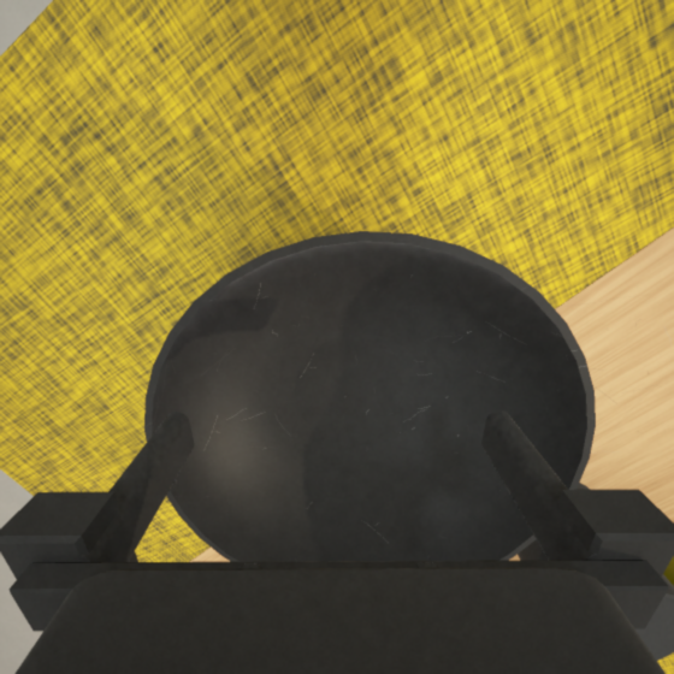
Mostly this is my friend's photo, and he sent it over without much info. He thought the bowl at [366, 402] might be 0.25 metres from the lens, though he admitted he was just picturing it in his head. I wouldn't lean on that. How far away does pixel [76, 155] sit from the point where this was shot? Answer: About 0.147 metres
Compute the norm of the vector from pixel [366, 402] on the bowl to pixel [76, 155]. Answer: About 0.178 metres
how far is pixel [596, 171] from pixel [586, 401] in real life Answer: About 0.099 metres
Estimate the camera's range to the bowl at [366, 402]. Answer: About 0.184 metres
